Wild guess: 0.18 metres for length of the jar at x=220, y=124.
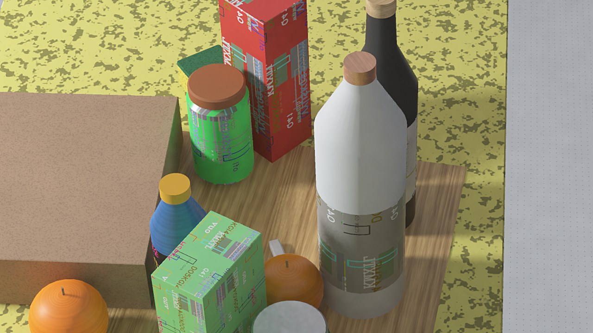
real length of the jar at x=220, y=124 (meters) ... 0.14
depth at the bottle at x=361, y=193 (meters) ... 1.5
